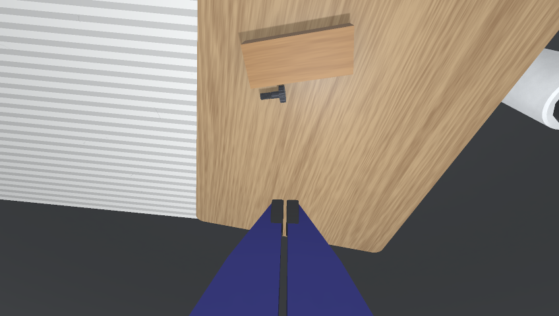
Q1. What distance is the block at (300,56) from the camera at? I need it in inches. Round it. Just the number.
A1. 11

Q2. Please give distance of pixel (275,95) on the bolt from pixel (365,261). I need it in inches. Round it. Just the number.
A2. 76

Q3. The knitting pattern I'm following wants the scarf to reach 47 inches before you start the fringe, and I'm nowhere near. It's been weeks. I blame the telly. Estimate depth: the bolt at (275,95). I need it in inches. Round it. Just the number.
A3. 13

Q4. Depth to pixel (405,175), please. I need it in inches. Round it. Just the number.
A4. 17

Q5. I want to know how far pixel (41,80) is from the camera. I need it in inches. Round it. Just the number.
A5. 14

